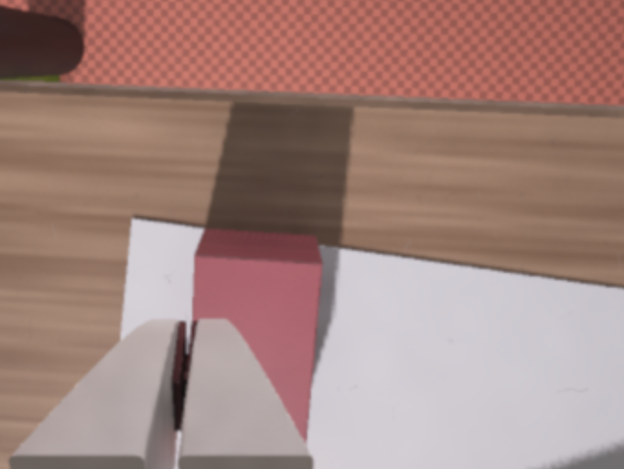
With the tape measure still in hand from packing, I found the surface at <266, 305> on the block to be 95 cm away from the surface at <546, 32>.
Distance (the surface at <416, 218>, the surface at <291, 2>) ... 83.2 cm
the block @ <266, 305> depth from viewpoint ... 15.2 cm
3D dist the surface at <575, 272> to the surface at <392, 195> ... 5.5 cm
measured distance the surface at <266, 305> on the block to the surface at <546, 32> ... 95 cm
